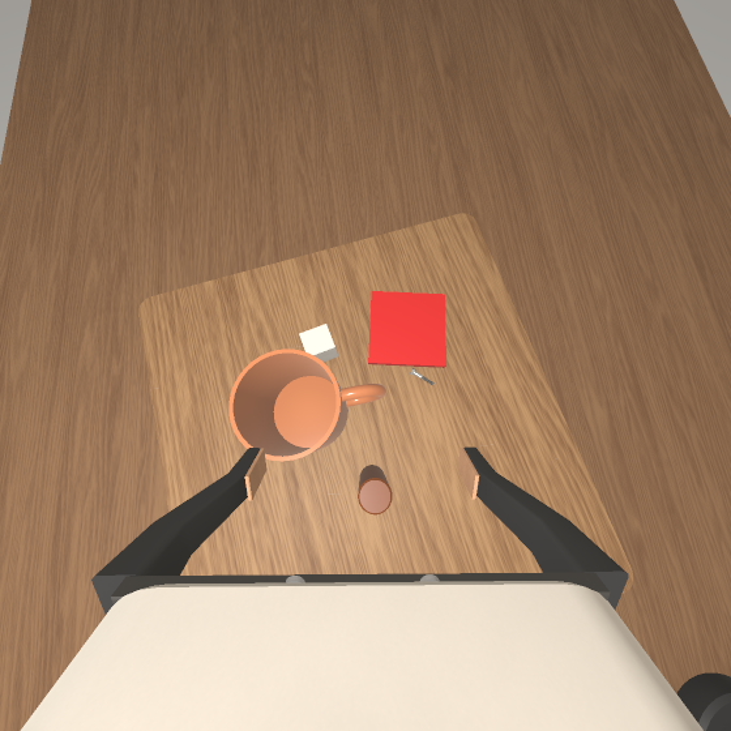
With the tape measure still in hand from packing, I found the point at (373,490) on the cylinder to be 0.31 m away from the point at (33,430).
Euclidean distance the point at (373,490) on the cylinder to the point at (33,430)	0.31 m
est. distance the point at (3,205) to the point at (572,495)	0.63 m
